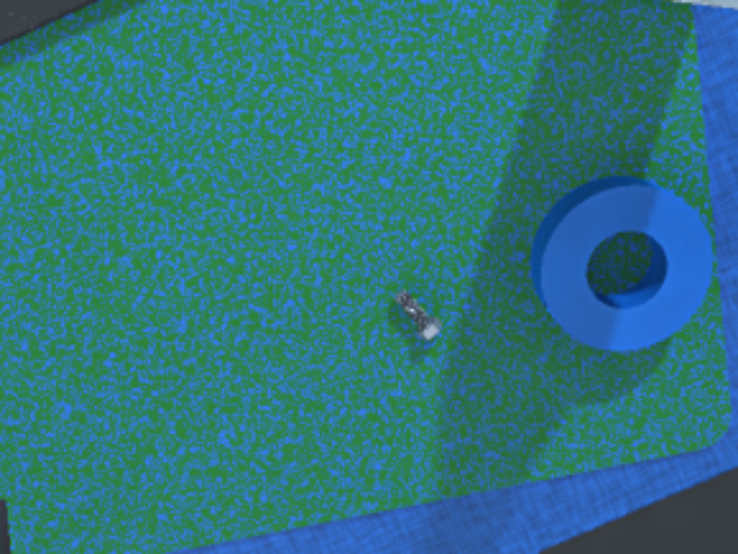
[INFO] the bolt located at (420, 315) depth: 0.459m
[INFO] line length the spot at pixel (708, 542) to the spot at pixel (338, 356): 1.221m
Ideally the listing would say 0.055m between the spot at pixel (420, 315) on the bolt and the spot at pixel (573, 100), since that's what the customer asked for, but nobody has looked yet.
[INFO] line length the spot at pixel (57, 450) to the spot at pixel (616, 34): 0.286m
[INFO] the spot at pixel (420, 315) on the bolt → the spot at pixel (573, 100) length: 0.104m
